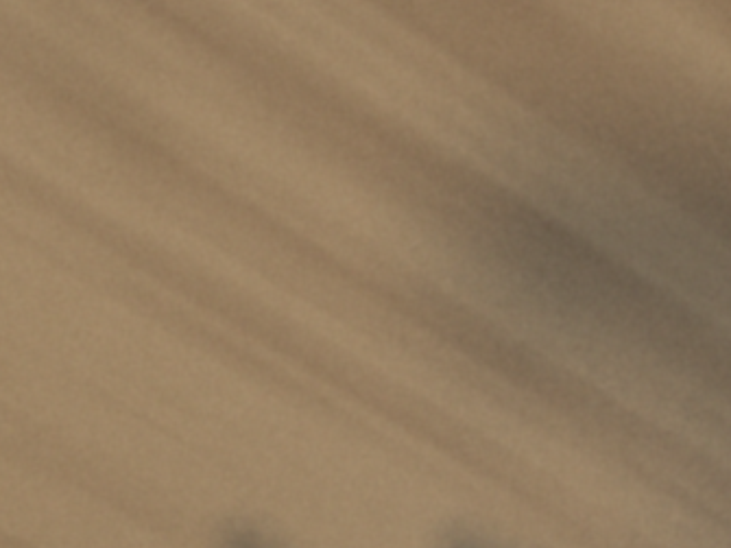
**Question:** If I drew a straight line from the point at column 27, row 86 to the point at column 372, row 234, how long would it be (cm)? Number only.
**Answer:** 4

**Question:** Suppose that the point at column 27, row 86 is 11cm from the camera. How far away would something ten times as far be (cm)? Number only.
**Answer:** 110

